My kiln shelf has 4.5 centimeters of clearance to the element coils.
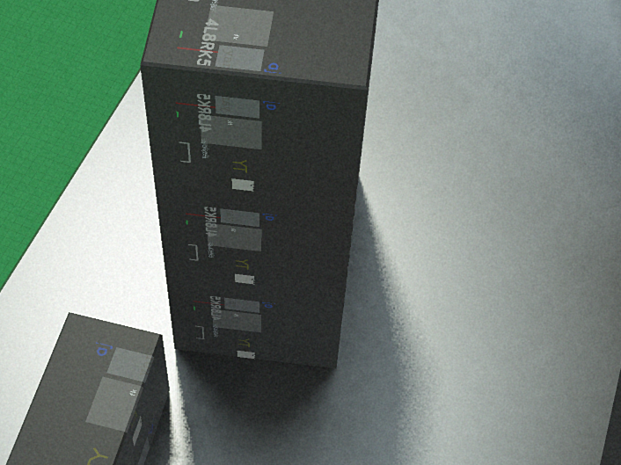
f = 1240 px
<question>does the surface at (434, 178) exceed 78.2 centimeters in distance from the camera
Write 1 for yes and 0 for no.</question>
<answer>0</answer>
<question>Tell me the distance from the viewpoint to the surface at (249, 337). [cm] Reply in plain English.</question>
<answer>47.8 centimeters or so.</answer>
